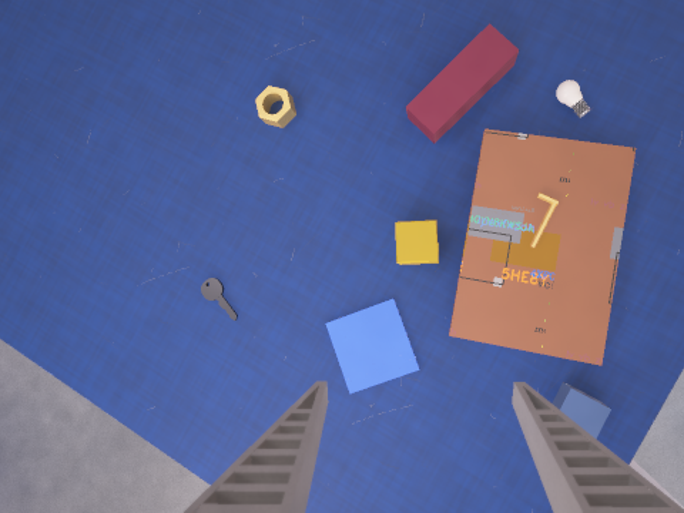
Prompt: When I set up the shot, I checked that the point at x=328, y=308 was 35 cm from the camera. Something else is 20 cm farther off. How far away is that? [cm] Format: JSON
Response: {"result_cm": 55}

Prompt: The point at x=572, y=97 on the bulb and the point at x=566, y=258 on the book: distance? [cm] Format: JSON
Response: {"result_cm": 12}

